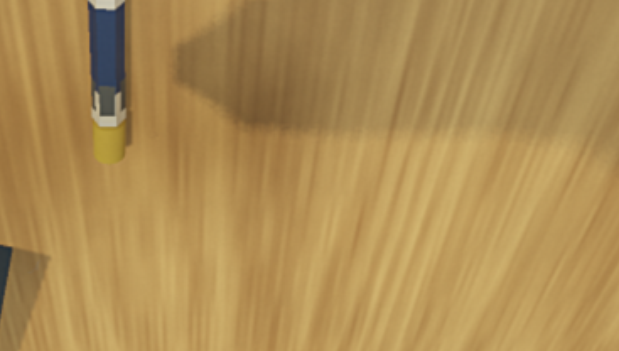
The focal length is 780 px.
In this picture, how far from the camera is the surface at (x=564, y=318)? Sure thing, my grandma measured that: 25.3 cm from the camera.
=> 25.3 cm.
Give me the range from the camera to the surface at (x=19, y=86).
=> 16.3 cm.
